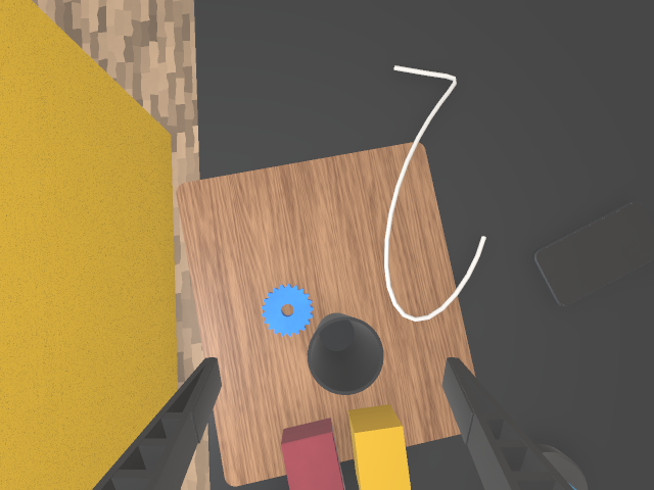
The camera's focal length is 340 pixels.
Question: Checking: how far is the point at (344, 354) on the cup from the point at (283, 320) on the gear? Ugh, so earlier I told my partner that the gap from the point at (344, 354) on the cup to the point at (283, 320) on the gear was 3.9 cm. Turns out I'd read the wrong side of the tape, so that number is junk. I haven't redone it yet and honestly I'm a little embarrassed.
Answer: 8 cm

